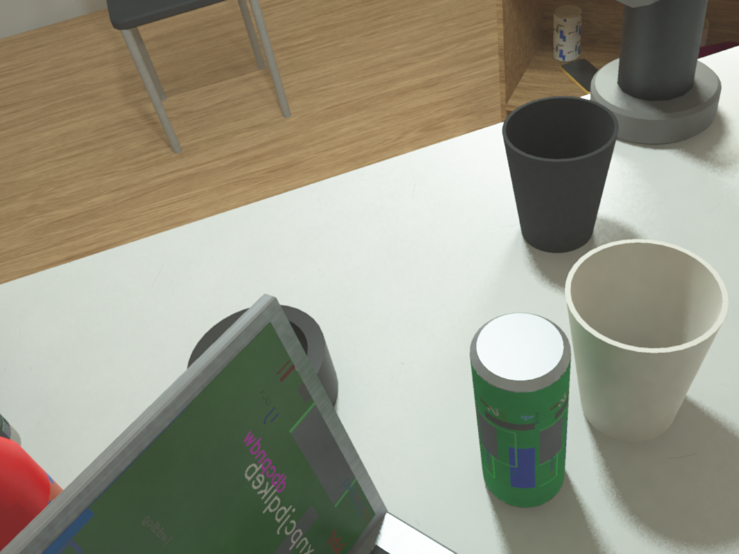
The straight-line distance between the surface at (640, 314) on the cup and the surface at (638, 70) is 29.7cm.
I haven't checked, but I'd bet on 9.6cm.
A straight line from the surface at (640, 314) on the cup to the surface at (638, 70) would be 29.7cm long.
